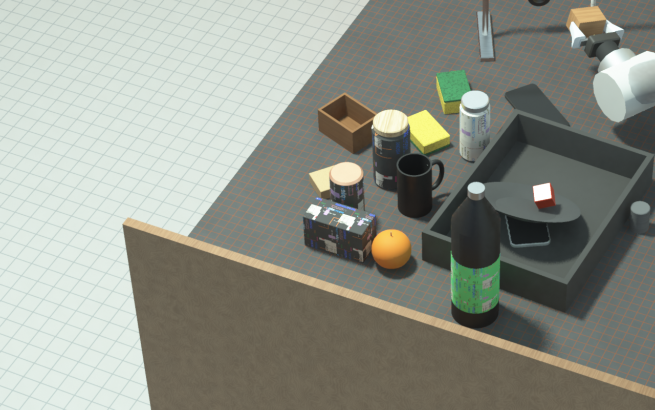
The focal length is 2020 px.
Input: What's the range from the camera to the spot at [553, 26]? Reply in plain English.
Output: It's roughly 4.35 m from the lens.
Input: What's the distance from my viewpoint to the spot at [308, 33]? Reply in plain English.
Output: Around 5.76 m.
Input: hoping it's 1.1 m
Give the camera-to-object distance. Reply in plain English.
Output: It's about 5.76 m away.
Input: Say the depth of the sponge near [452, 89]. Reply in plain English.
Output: Roughly 4.15 m.
